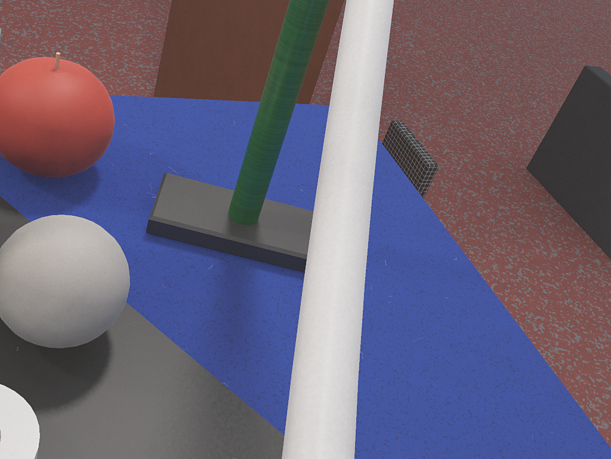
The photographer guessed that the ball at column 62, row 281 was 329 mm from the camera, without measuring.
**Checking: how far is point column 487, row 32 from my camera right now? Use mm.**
3623 mm

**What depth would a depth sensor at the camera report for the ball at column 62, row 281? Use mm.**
350 mm

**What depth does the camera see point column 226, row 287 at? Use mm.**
462 mm

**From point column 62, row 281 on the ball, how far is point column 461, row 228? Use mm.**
1977 mm

